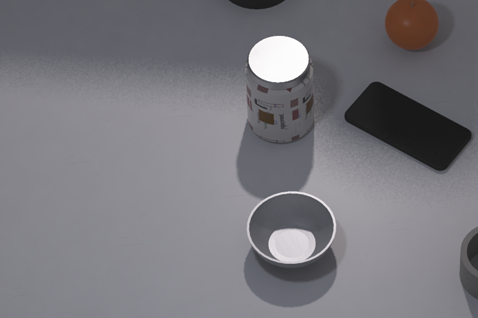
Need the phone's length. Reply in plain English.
Around 0.16 m long.
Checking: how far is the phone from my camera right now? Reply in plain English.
The depth is 3.57 m.
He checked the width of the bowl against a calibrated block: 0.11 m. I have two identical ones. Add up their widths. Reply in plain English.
Going by the figure you gave, it's 0.22 m.
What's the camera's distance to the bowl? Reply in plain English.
The camera is 3.37 m from the bowl.
